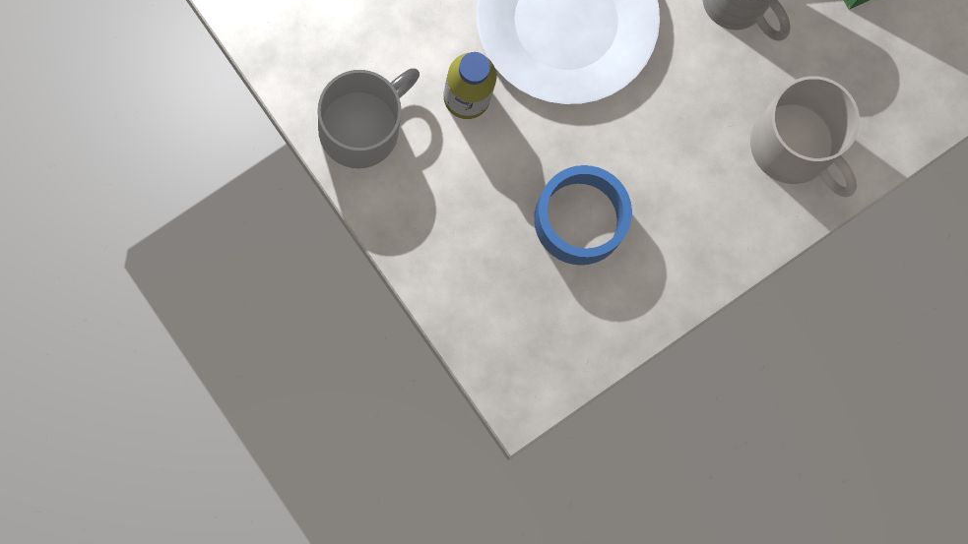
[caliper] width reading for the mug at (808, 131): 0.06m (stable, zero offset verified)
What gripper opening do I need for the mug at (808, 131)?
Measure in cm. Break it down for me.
Actual size ≈ 6.0 cm (from the question)
So the width is 6.0 cm.
